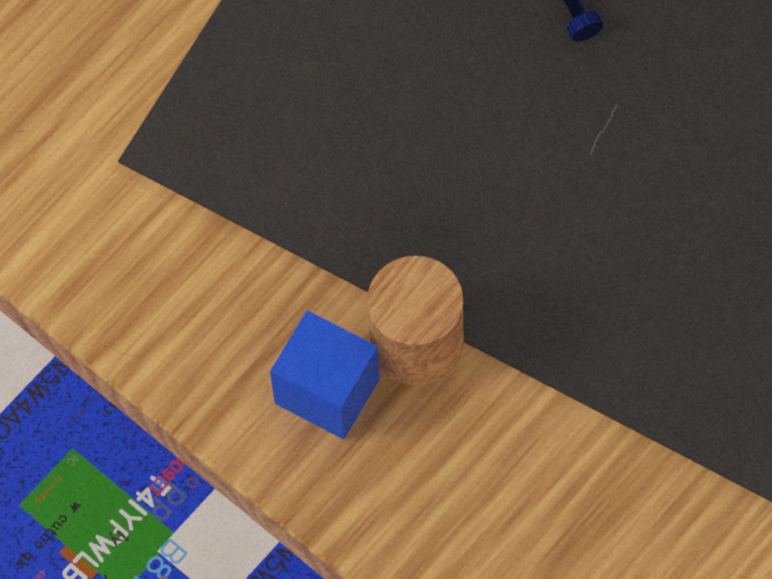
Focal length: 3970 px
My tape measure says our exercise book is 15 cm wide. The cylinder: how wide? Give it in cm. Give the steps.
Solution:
Depth ≈ 153.4 cm
Edge pixels: (369, 320), (462, 320)
Span in the image = 462 - 369 = 93 px
Actual span = depth · span in the image / focal length = 153.4 · 93 / 3970 = 3.6 cm
